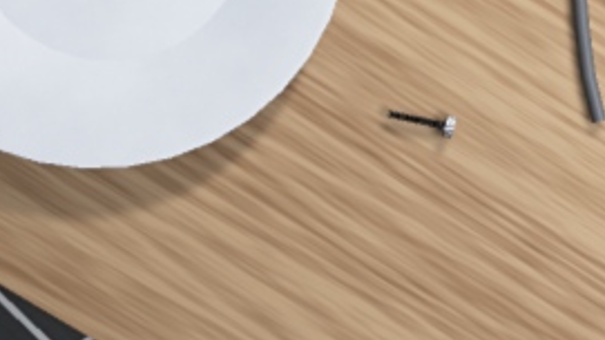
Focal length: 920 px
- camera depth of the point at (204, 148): 40.3 cm.
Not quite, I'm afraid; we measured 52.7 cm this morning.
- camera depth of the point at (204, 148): 52.7 cm.
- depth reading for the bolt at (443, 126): 51.2 cm.
